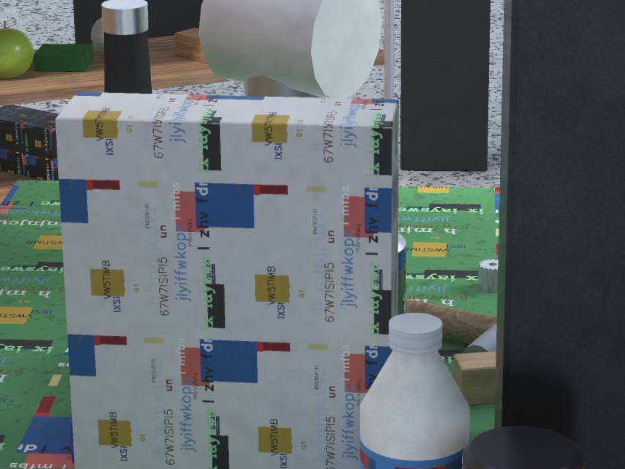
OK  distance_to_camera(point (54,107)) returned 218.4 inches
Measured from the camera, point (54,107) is 218.4 inches away.
